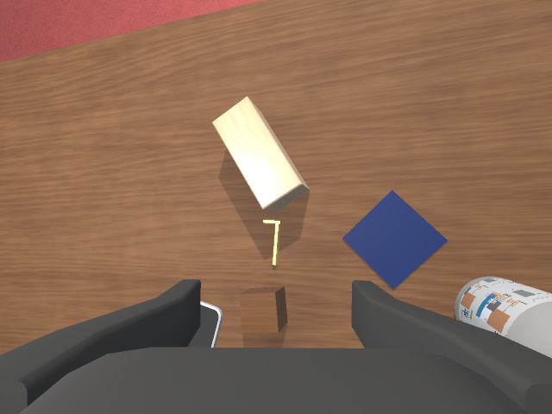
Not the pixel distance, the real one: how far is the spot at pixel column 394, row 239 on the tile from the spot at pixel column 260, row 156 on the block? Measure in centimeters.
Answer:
17 centimetres
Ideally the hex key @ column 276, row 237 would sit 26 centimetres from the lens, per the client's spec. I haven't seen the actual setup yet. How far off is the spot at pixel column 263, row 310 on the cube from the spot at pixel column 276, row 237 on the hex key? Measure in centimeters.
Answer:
8 centimetres
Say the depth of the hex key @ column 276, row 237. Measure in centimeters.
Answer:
37 centimetres
